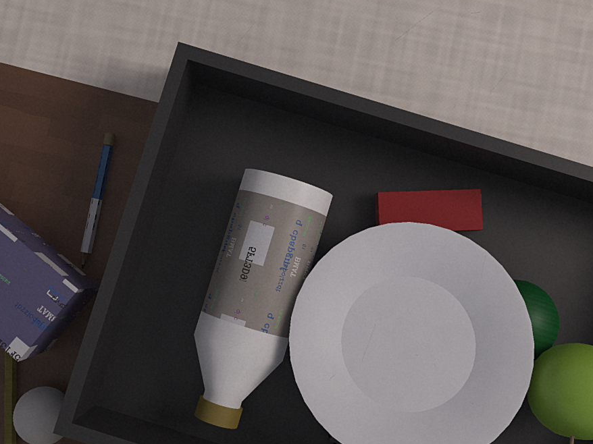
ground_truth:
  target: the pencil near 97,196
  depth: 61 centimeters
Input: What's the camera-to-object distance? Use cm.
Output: 61 centimeters
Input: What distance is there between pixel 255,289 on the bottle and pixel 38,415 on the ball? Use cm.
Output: 17.1 centimeters
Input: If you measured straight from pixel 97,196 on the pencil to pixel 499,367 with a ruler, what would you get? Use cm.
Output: 30.2 centimeters
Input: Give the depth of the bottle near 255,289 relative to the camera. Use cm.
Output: 55.1 centimeters
